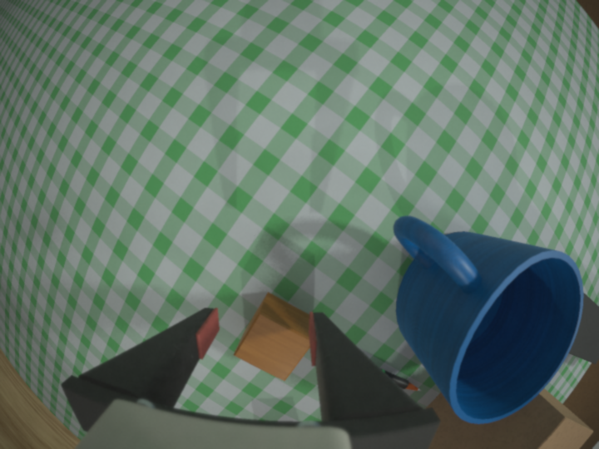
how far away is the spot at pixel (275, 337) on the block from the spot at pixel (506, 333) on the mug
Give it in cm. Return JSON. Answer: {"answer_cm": 15.1}
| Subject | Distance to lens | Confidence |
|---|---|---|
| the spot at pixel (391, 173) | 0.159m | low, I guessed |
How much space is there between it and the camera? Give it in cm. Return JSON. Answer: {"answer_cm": 14.8}
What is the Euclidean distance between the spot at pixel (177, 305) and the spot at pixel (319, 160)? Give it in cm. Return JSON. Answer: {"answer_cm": 12.8}
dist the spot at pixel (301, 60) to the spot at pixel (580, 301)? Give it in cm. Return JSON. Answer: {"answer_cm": 20.8}
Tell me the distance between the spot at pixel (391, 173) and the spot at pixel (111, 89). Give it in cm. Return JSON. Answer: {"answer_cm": 20.7}
